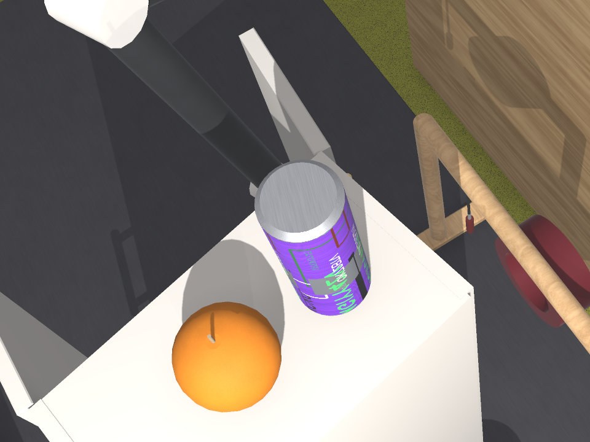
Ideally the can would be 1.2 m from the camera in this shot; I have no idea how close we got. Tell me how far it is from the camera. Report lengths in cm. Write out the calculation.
True span ~ 5.1 cm
Edges: (274, 251), (355, 224)
Span in the image = sqrt((355 - 274)**2 + (251 - 224)**2) = 85 px
Focal length ~ 950 px
Depth = focal length * true span / span in the image = 950 * 5.1 / 85 = 57.0 cm
